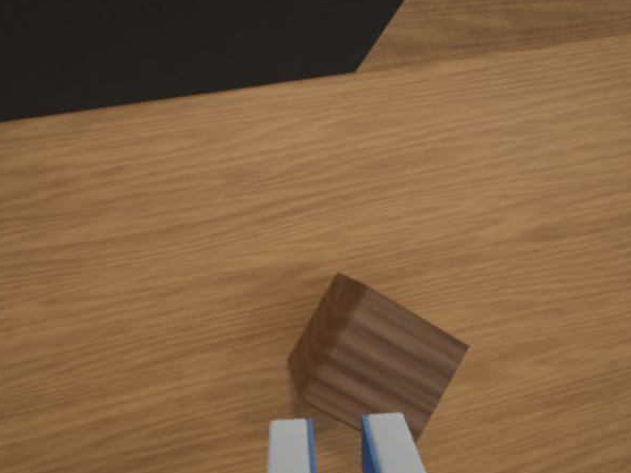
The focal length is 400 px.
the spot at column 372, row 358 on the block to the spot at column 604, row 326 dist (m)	0.159
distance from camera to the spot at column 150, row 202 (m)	0.188
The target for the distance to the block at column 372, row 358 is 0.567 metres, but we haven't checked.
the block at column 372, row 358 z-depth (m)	0.154
